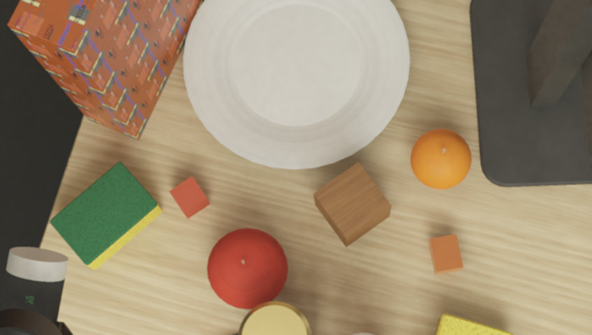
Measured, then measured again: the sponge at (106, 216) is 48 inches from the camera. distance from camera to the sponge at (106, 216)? 48 inches.
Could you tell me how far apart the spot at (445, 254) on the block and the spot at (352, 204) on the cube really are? 5 inches.
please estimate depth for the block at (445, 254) 47.6 inches.
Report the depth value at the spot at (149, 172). 50.2 inches.
